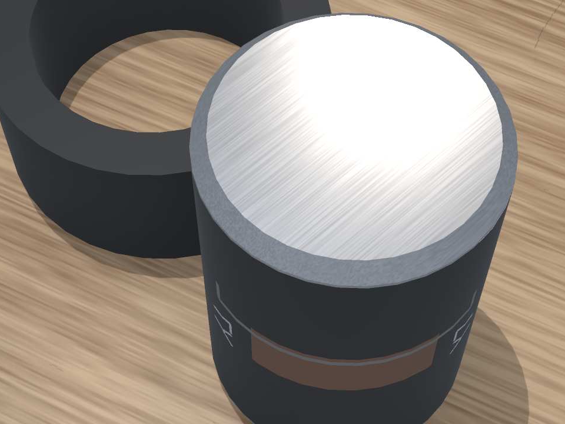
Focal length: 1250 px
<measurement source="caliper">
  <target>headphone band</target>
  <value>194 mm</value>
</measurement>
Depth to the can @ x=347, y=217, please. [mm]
~267 mm
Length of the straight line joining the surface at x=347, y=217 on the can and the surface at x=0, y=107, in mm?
~134 mm
